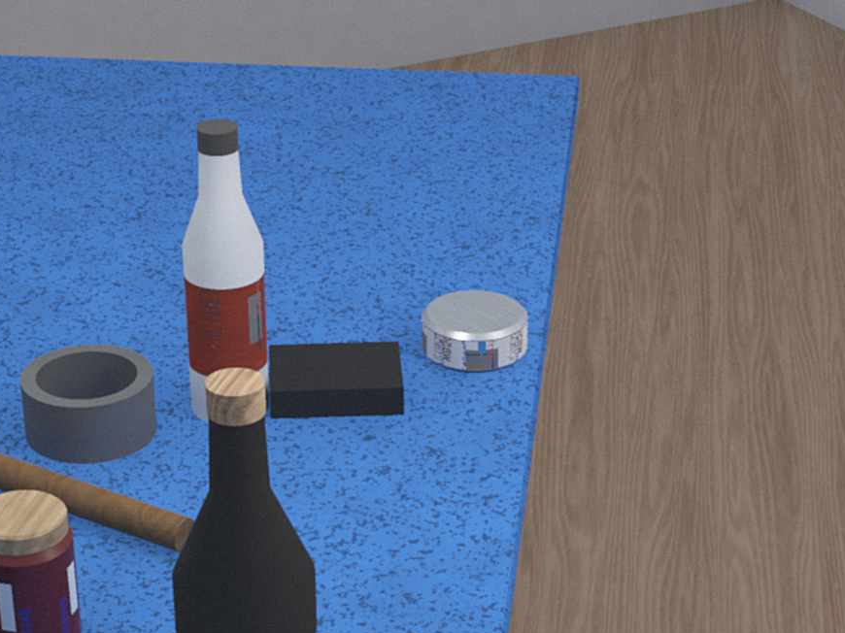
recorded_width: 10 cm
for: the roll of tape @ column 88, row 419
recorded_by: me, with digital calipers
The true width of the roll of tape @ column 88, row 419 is 10 cm.
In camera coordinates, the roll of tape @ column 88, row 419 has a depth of 166 cm.
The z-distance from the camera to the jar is 141 cm.
